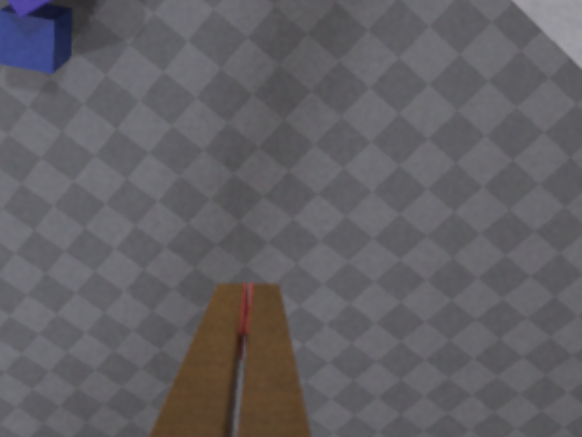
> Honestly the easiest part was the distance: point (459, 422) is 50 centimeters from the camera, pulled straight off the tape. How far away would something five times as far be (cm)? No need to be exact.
250 centimeters
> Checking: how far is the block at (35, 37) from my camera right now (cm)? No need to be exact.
34 centimeters
